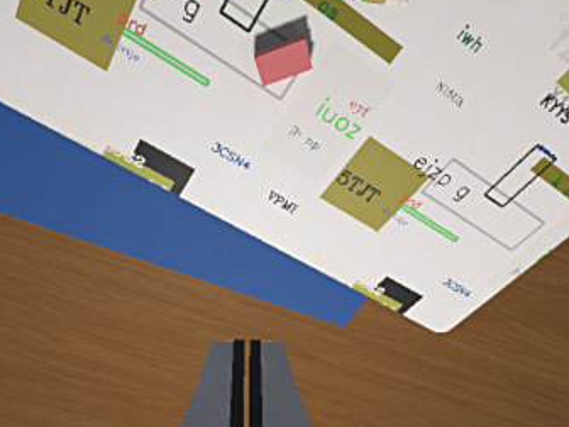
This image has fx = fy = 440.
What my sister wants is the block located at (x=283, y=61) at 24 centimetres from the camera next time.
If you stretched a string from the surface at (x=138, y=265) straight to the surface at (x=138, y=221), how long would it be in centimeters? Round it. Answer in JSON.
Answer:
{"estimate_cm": 98}
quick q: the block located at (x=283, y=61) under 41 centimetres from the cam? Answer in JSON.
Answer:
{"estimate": true}
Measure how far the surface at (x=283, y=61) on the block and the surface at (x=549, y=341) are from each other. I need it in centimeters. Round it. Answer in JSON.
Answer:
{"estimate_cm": 161}
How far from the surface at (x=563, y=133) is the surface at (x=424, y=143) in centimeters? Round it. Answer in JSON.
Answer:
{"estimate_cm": 9}
